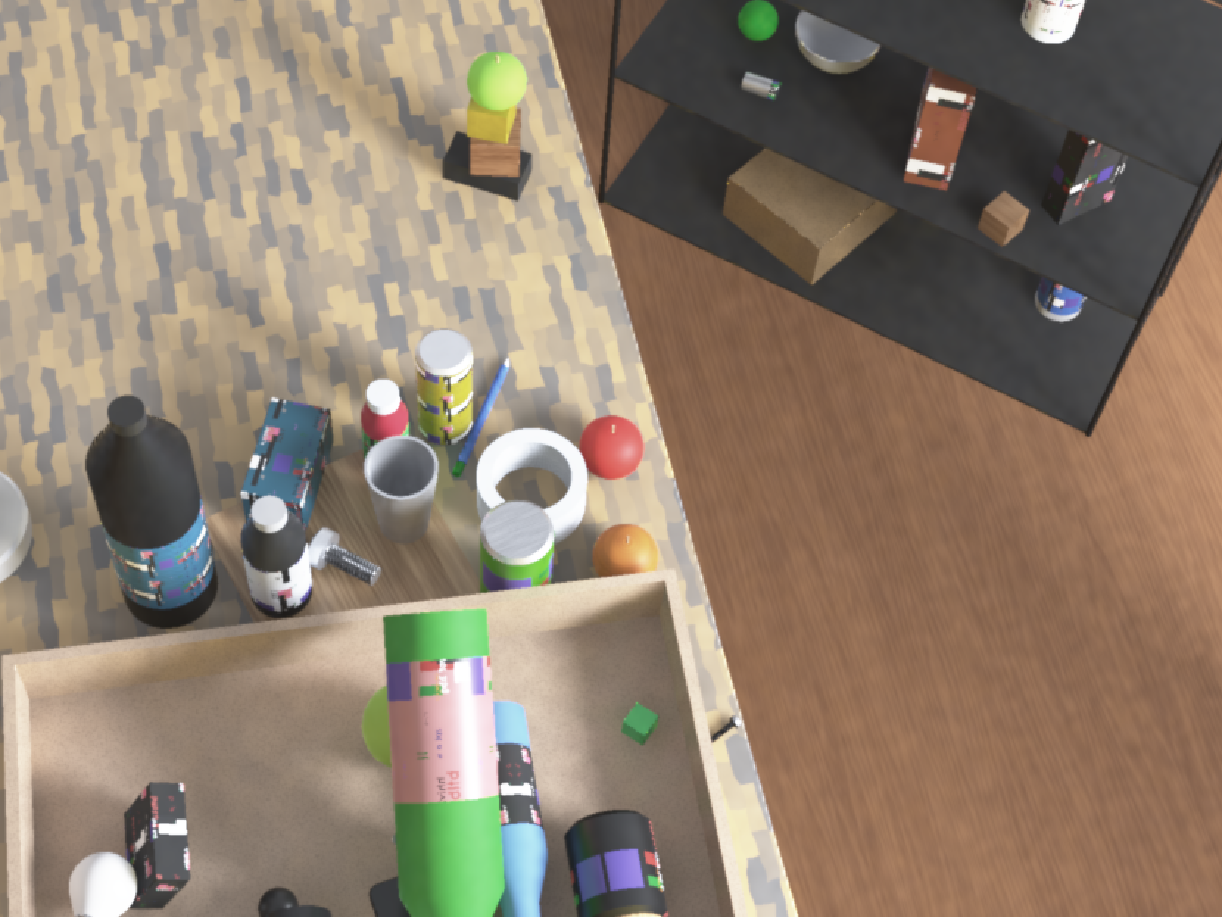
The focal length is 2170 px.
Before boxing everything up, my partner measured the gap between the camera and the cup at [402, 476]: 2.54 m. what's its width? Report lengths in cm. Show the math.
Distance from the camera ≈ 254.0 cm (your figure)
Edge pixels: (370, 489), (433, 489)
Size in pixels = 433 − 370 = 63 px
Physical size = distance from the camera × size in pixels / focal length = 254.0 × 63 / 2170 = 7.4 cm
